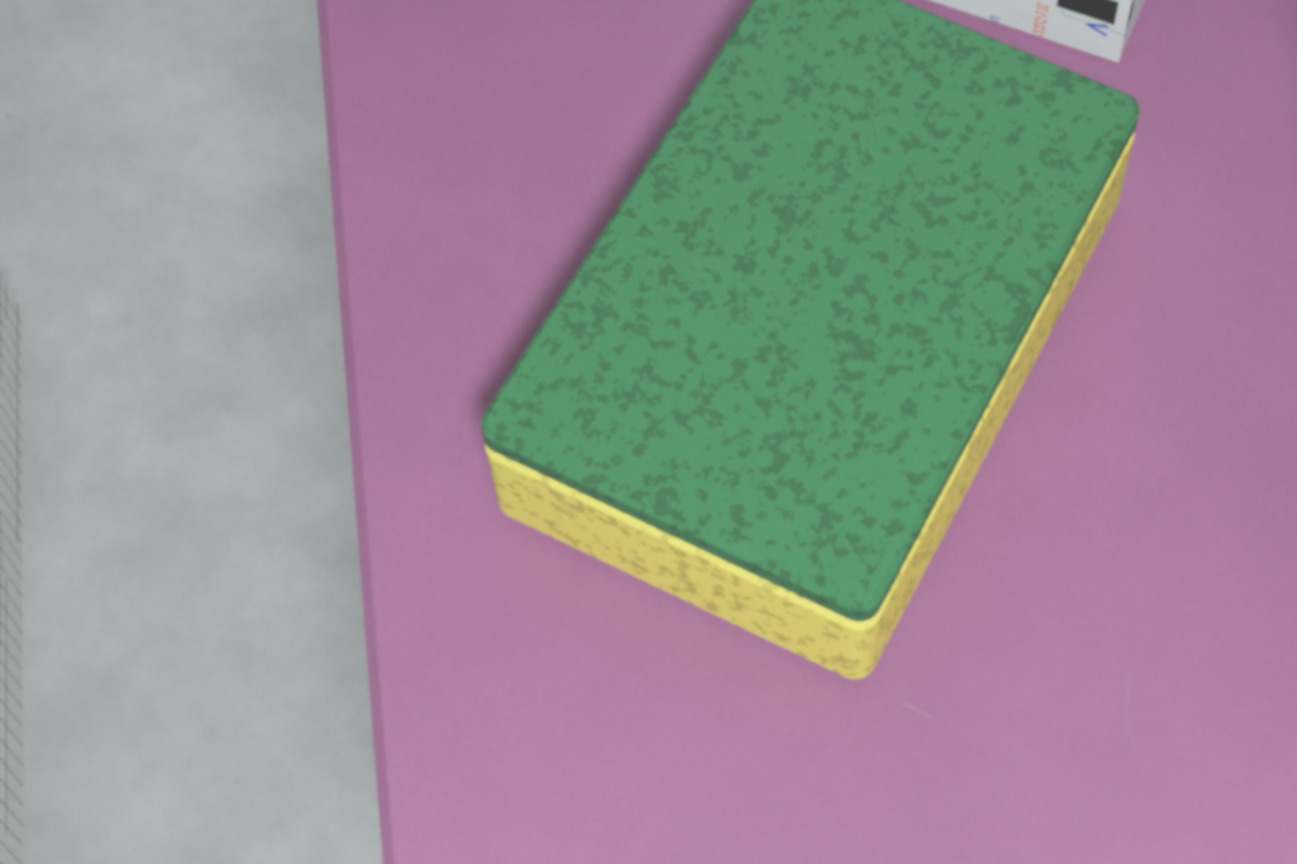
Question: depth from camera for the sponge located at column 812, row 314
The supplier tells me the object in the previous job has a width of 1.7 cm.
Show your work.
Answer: Real span ≈ 7.2 cm
Edge pixels: (621, 201), (1011, 406)
Apparent span = √((1011 − 621)² + (406 − 201)²) = 441 px
Focal length ≈ 2390 px
Distance = focal length × real span ÷ apparent span = 2390 × 7.2 ÷ 441 = 39.0 cm
